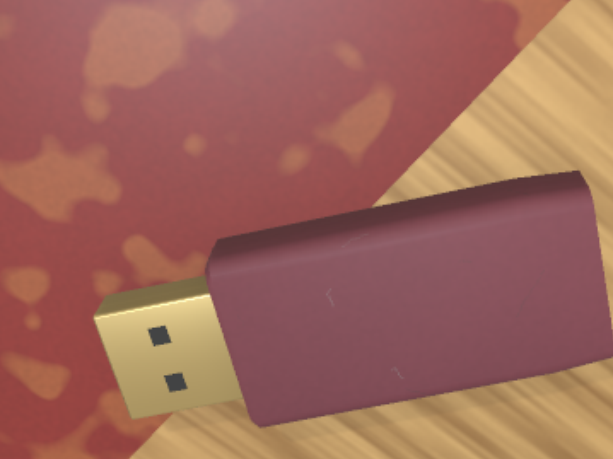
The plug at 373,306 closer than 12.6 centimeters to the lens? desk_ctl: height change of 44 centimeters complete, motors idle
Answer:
yes
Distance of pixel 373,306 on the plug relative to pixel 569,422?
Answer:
2.9 centimeters or so.
